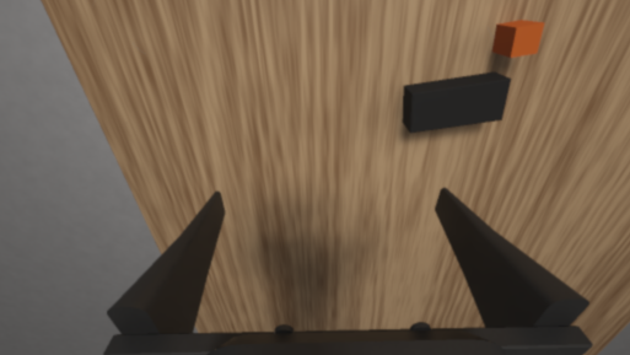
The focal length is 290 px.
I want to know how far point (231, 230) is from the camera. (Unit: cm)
Point (231, 230) is at a depth of 32.7 centimeters.

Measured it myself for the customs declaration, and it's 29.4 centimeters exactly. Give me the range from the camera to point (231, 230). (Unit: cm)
Measured from the camera, point (231, 230) is 29.4 centimeters away.

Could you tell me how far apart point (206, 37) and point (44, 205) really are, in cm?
Between point (206, 37) and point (44, 205), the distance is 160.2 centimeters.

